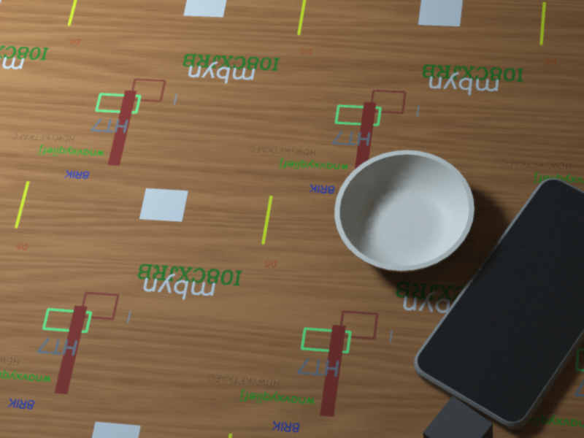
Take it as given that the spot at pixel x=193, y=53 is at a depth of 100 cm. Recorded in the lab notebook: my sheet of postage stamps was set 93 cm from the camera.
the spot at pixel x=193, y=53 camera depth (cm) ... 100
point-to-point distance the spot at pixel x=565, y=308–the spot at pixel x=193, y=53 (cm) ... 30.2
